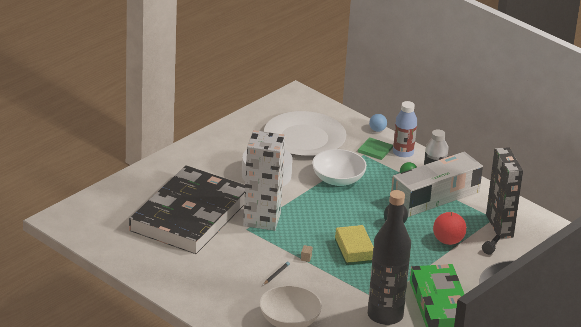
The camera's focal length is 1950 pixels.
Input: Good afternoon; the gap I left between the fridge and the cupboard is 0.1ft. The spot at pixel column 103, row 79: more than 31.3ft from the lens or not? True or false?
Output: False.
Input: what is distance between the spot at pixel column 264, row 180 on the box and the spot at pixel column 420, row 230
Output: 1.2ft.
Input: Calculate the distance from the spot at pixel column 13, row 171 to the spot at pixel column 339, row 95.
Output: 3.7ft.
